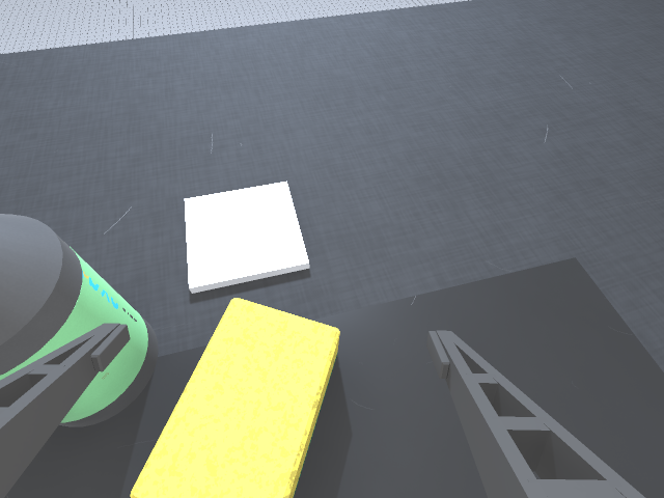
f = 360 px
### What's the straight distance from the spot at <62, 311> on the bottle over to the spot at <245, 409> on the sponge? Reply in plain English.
My estimate is 8.3 cm.

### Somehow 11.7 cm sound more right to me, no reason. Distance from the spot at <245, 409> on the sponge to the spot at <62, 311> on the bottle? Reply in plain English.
Close to 8.3 cm.

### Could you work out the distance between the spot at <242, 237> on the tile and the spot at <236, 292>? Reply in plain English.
It comes to 4 cm.

